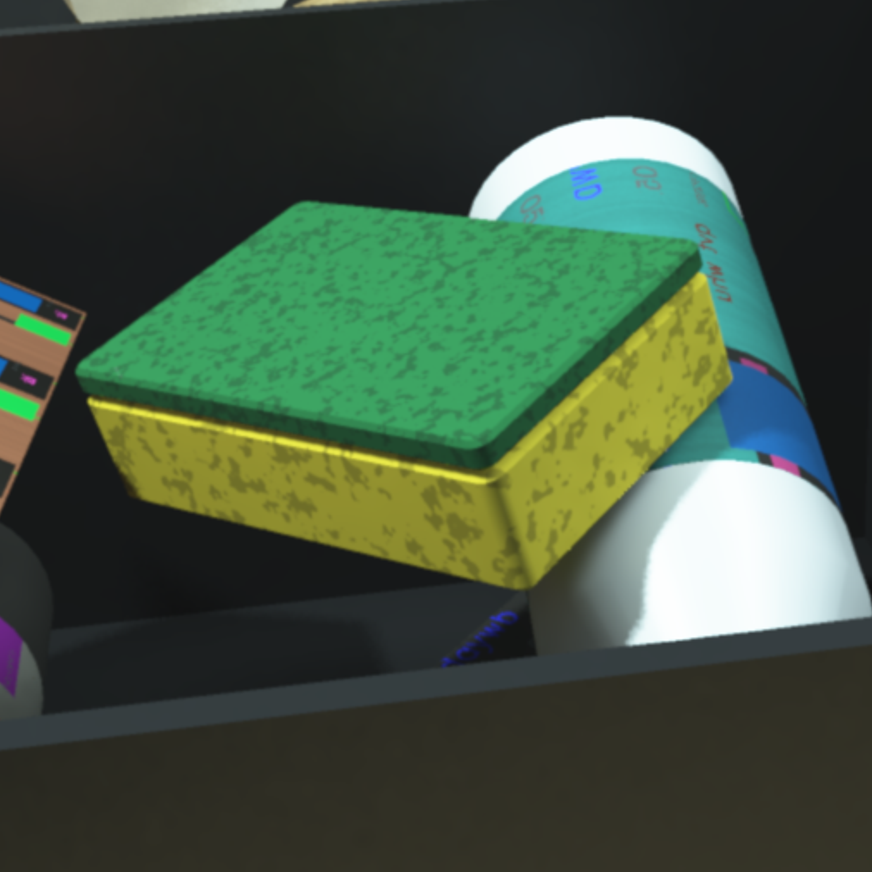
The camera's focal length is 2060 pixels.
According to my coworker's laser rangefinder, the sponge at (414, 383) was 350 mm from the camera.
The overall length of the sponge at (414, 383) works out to 117 mm.
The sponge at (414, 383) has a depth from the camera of 350 mm.
